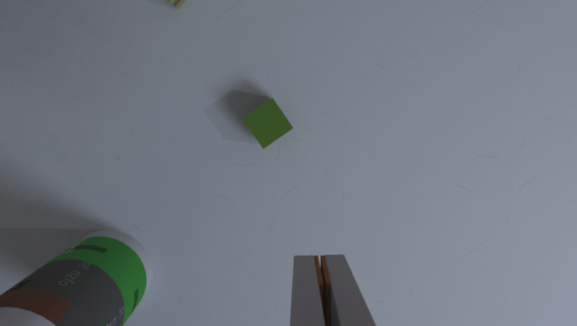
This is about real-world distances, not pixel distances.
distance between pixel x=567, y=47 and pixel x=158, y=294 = 0.359 metres.
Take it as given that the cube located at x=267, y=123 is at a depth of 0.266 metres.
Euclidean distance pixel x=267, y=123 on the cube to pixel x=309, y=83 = 0.048 metres.
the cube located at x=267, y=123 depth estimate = 0.266 metres.
